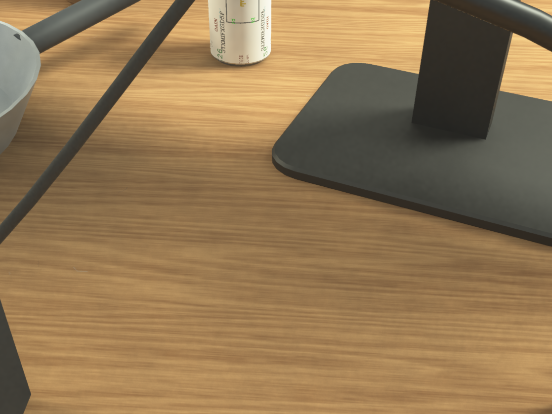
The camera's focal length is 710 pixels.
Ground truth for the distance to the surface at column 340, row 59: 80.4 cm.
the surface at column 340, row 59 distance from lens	80.4 cm
